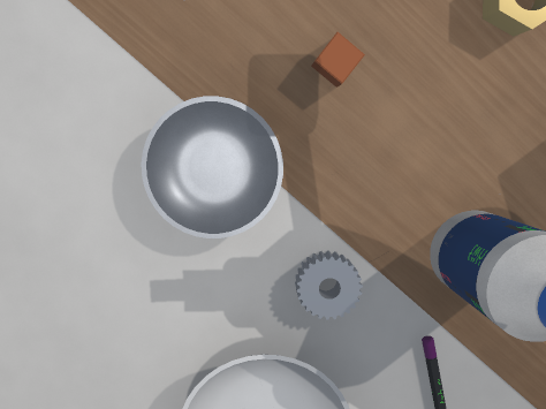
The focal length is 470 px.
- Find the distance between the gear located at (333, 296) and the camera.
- 302mm
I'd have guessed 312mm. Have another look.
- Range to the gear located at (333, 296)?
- 302mm
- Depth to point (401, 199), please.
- 308mm
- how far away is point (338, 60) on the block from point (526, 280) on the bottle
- 152mm
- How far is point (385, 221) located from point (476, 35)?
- 126mm
